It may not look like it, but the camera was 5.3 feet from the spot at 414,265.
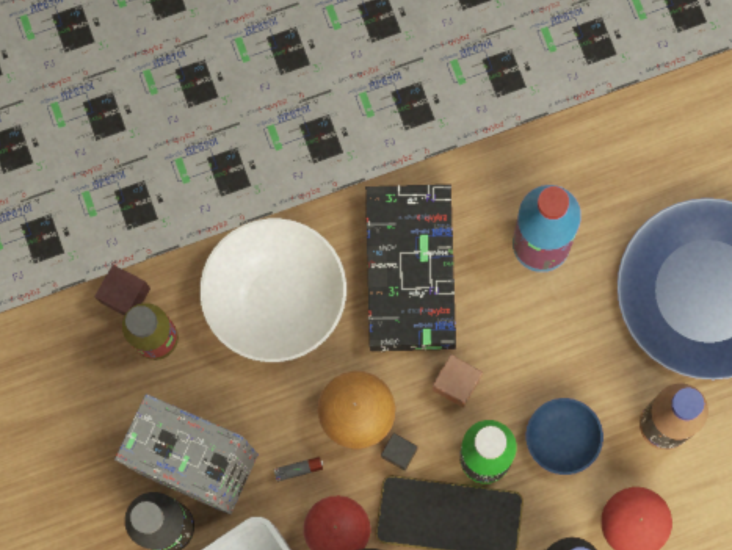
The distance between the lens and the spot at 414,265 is 5.3 feet.
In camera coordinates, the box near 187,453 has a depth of 4.8 feet.
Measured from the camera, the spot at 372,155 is 8.2 feet away.
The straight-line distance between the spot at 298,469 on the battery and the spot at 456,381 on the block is 0.5 feet.
